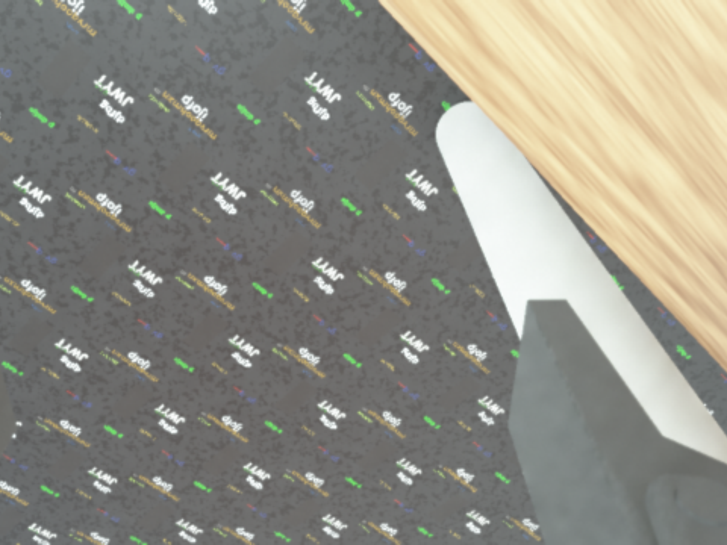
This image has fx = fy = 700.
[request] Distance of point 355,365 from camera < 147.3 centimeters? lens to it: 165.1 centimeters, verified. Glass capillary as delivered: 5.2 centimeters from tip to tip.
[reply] nope
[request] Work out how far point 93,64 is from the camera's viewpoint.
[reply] 128.7 centimeters
